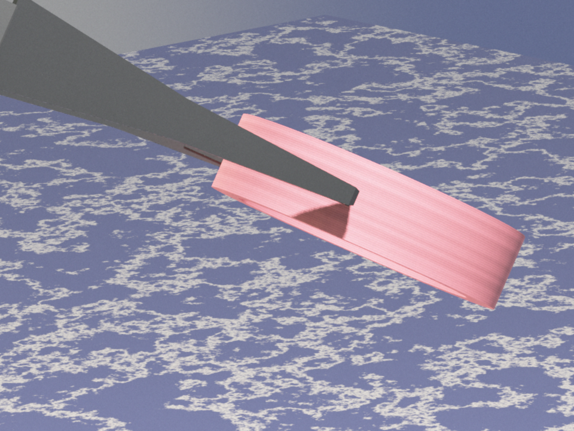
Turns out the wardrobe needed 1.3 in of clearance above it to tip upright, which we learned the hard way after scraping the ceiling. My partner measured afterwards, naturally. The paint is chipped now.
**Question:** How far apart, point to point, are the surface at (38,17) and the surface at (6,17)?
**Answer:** 0.5 in

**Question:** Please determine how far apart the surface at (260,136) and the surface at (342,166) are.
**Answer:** 1.2 in

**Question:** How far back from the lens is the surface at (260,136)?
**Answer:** 37.3 in

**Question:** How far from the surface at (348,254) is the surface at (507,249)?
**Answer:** 159.1 in

